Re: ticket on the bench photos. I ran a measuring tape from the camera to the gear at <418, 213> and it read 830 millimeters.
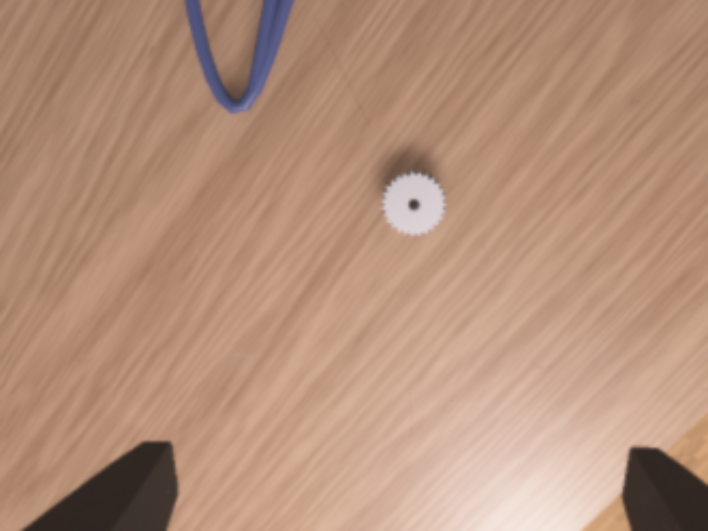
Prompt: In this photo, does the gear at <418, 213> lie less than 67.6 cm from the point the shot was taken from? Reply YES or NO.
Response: NO

